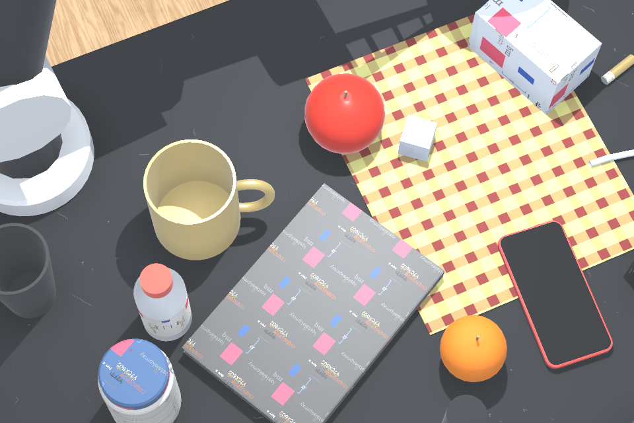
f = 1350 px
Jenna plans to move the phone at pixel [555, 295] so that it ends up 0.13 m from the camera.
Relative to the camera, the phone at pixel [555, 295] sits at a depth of 1.36 m.
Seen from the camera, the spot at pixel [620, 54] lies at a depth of 1.48 m.
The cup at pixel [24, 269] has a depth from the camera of 1.36 m.
